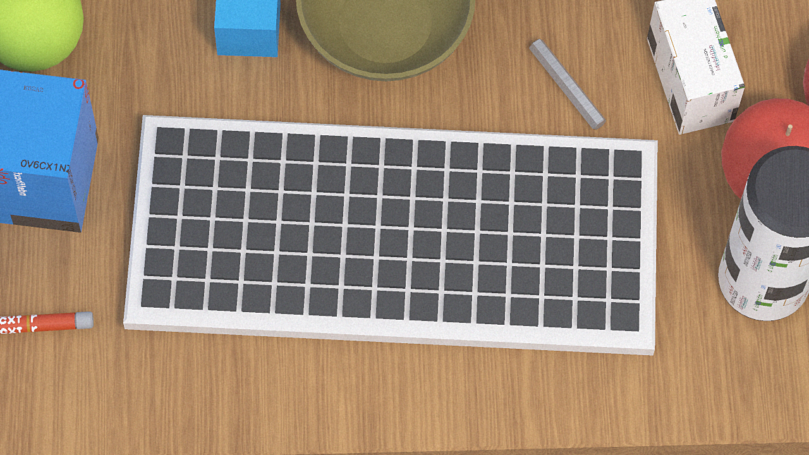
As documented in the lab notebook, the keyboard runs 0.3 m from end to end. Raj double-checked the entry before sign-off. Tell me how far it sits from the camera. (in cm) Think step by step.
True size = 30.0 cm (given)
Edge pixels: (132, 221), (655, 247)
Apparent size = √((655 − 132)² + (247 − 221)²) = 524 px
Focal length ≈ 2710 px
Distance from the camera = focal length × true size ÷ apparent size = 2710 × 30.0 ÷ 524 = 155.2 cm
